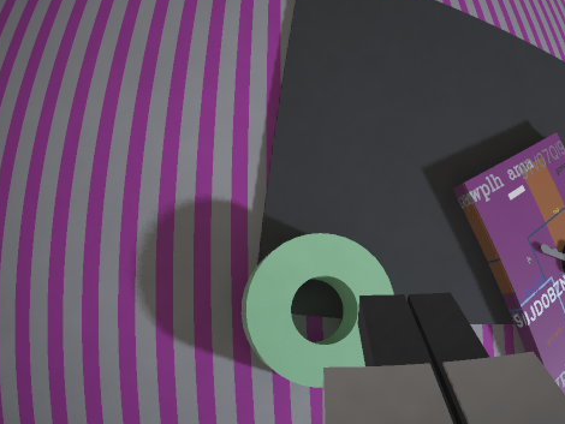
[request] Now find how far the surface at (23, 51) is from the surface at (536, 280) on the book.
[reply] 353 millimeters
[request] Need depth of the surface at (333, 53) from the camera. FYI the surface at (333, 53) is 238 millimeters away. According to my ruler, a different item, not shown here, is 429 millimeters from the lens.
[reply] 238 millimeters
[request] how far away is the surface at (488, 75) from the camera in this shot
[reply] 268 millimeters
